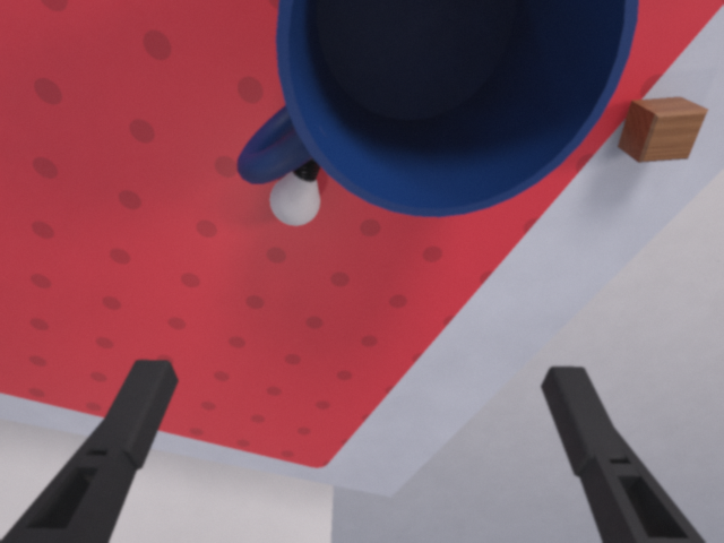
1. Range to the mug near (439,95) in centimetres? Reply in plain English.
18.7 centimetres or so.
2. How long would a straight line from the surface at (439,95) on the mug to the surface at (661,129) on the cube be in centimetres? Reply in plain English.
It's about 9.5 centimetres.
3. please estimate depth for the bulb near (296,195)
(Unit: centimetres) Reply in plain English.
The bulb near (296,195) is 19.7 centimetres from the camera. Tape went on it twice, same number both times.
No need to estimate: it's 19.7 centimetres.
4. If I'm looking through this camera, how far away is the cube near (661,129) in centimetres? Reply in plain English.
It's 17.9 centimetres away.
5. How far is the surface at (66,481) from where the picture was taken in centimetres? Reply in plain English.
8.5 centimetres.
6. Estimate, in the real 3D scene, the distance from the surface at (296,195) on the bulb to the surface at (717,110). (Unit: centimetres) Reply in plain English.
20 centimetres
